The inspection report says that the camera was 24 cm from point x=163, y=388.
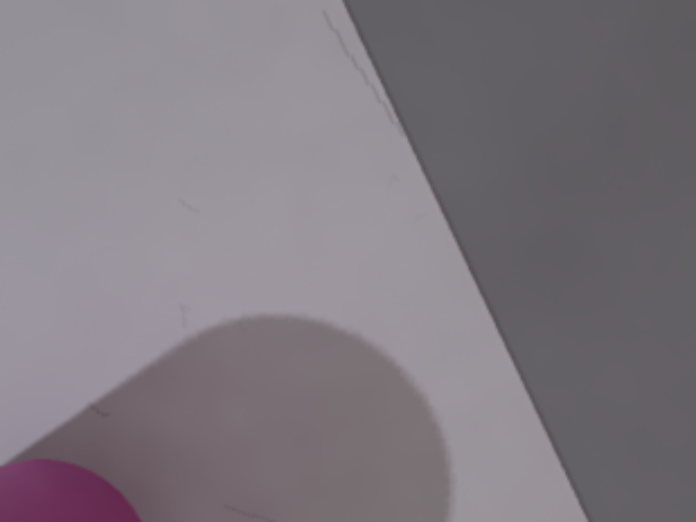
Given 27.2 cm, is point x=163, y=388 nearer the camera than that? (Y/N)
Y

